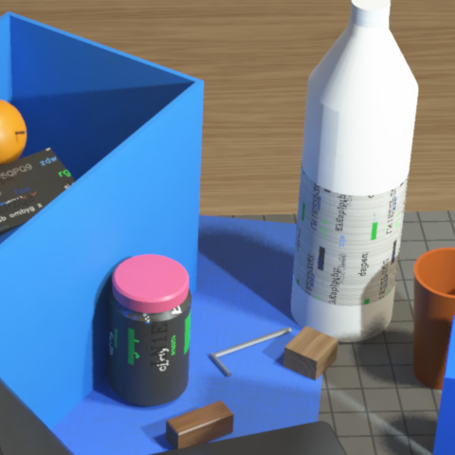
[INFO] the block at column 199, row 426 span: 0.06 metres
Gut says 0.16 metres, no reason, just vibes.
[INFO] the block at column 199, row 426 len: 0.06 metres
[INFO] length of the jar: 0.13 metres
